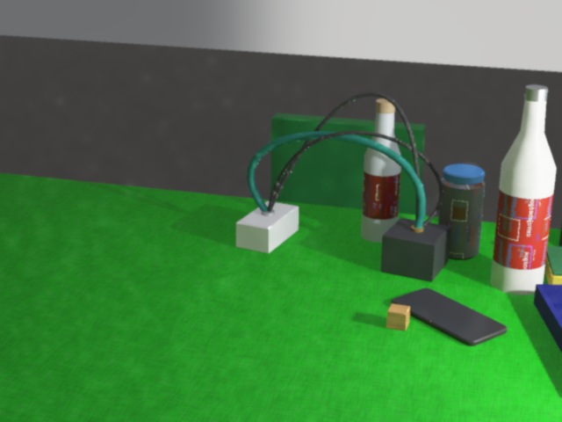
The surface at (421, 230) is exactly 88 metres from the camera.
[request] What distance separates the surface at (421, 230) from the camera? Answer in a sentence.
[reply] I think there's been a mix-up: it looks like 1.527 metres, not 88 metres.
